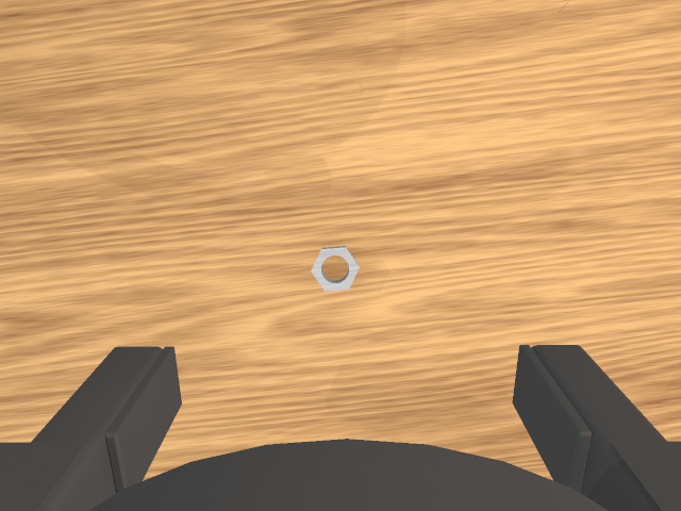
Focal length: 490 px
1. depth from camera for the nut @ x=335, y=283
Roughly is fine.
15cm
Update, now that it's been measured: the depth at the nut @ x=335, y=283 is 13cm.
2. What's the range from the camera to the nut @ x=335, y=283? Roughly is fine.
13cm
